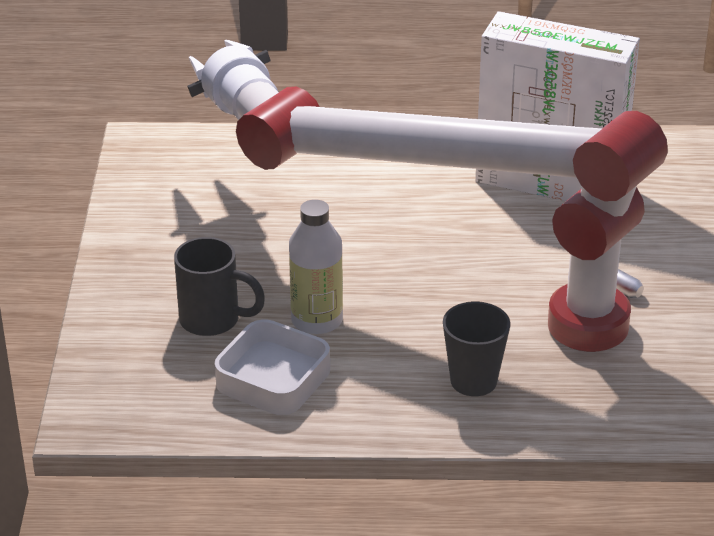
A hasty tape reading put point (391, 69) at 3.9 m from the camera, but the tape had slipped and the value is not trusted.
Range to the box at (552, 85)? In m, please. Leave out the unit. 2.11
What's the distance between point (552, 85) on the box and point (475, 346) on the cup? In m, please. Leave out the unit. 0.39
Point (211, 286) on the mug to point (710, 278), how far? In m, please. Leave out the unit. 0.56
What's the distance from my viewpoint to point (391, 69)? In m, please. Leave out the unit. 3.7
